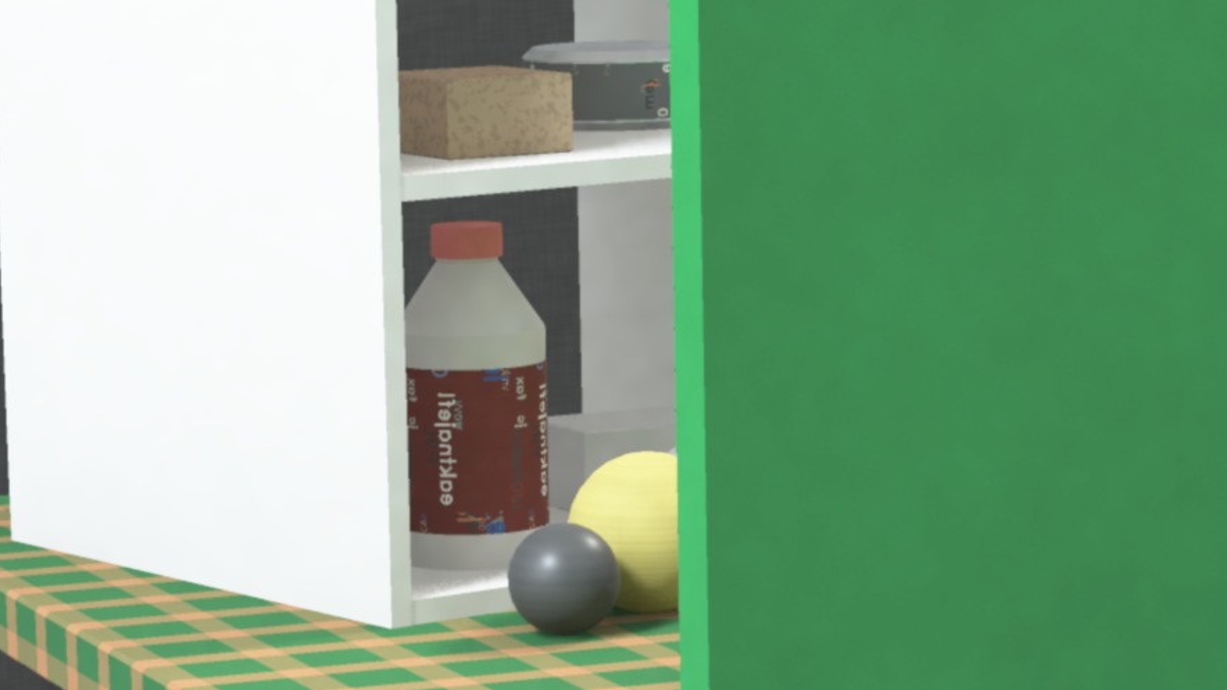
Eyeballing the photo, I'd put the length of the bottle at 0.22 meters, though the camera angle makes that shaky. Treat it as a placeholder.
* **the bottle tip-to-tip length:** 0.15 meters
